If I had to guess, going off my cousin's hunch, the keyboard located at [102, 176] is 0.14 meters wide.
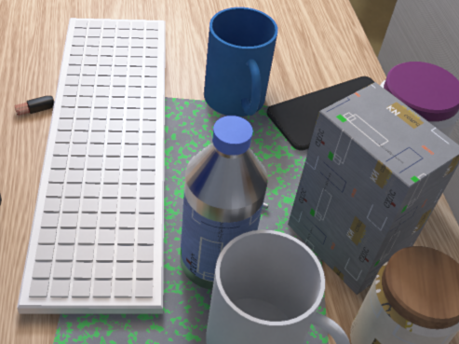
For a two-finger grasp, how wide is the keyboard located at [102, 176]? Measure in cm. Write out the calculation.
Distance ≈ 66.2 cm
Edge pixels: (43, 165), (163, 167)
Size in the image = √((163 - 43)² + (167 - 165)²) = 120 px
Focal length ≈ 620 px
True size = distance · size in the image / focal length = 66.2 · 120 / 620 = 12.8 cm
